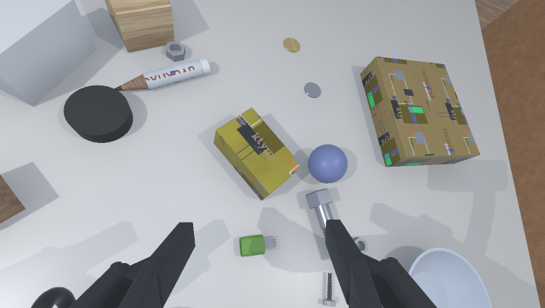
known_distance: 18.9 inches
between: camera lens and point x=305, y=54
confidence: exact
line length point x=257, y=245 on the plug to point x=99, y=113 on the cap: 9.9 inches
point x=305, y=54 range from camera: 18.9 inches
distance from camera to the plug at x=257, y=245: 12.6 inches
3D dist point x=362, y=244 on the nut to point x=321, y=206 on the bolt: 3.5 inches
